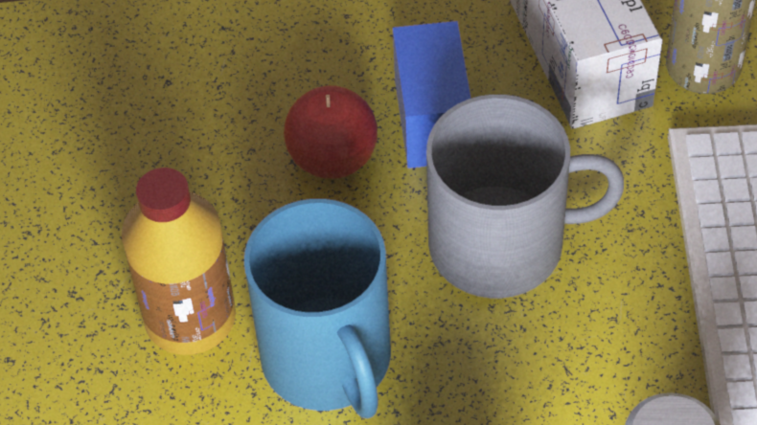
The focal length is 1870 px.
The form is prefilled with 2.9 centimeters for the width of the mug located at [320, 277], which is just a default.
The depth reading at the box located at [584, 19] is 124.1 centimeters.
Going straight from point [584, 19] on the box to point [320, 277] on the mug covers 24.7 centimeters.
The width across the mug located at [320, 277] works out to 8 centimeters.
